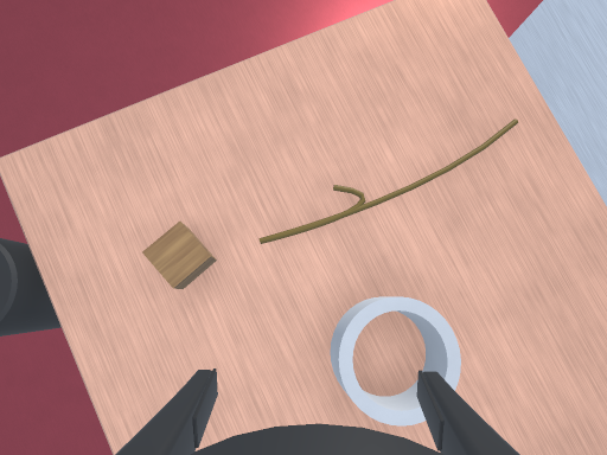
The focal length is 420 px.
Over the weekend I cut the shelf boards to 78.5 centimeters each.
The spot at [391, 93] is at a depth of 42.3 centimeters.
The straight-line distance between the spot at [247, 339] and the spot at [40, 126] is 120 centimeters.
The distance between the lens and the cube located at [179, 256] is 34.3 centimeters.
